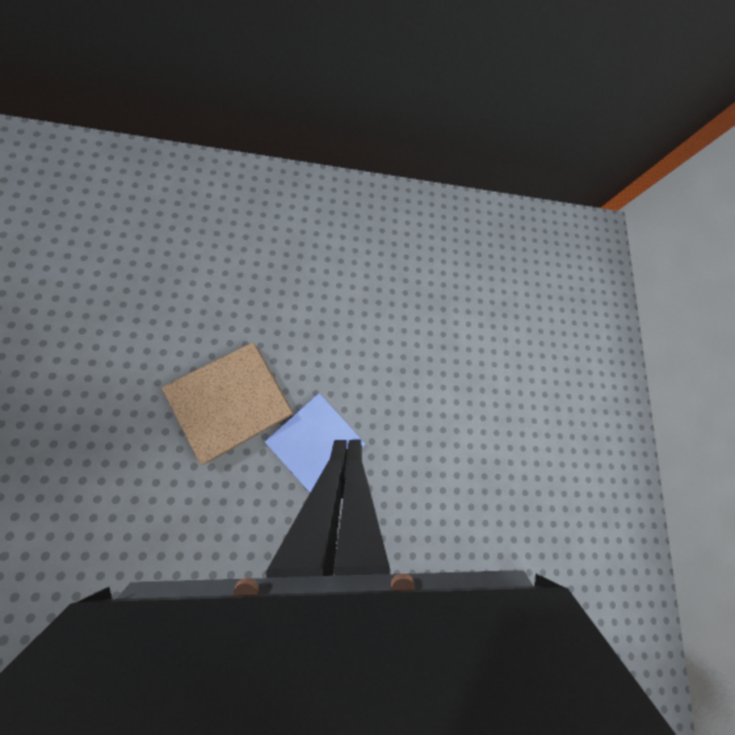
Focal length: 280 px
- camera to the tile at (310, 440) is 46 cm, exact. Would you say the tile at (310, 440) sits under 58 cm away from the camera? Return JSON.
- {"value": true}
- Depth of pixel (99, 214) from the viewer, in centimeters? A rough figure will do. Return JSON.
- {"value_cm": 49}
